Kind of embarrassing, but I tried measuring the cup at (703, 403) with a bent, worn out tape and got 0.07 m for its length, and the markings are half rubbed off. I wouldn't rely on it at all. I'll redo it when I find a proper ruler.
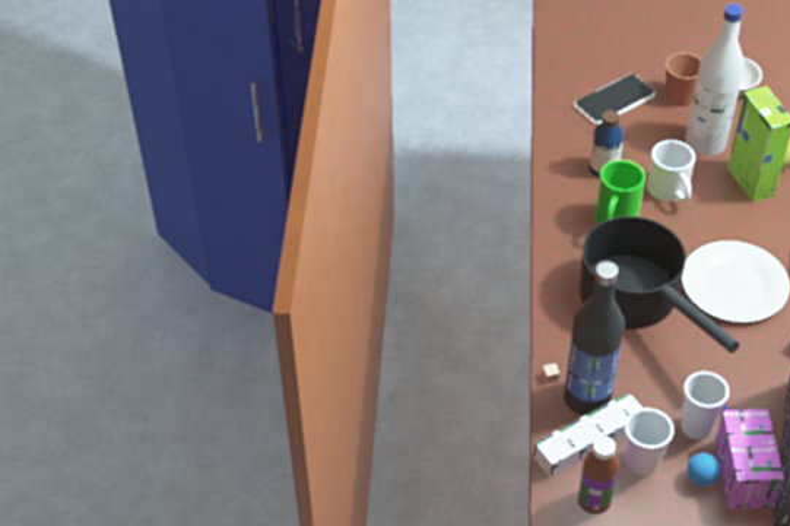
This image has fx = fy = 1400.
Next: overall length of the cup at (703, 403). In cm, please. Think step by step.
Depth ≈ 215.4 cm
Edges: (701, 438), (708, 372)
Size in pixels = √((708 - 701)² + (438 - 372)²) = 66 px
Physical size = depth × size in pixels / focal length = 215.4 × 66 / 1400 = 10.2 cm
